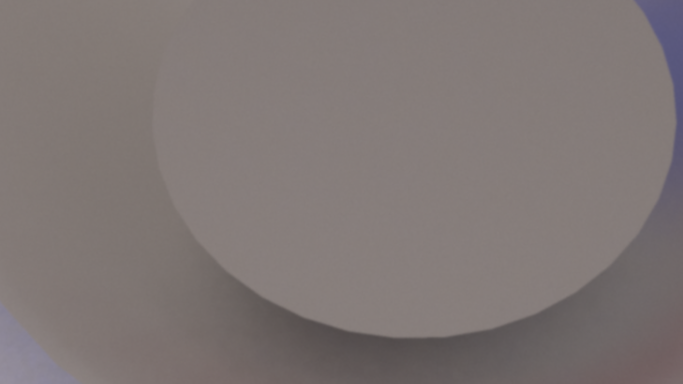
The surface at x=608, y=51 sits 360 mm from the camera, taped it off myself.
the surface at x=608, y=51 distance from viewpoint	360 mm
